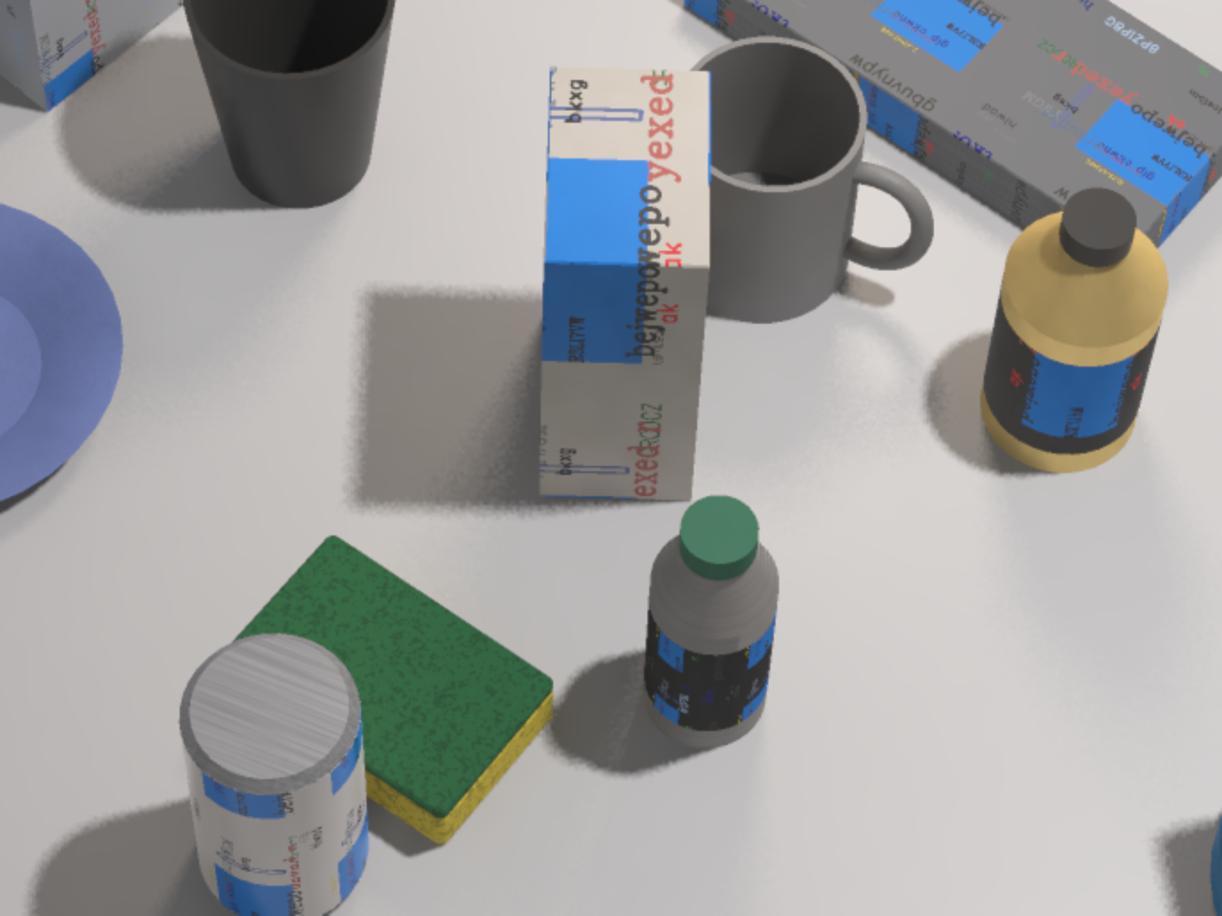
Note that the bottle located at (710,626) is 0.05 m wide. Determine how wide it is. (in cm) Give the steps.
Physical span: about 5.0 cm (as stated)
No estimate is needed, so the answer is 5.0 cm.
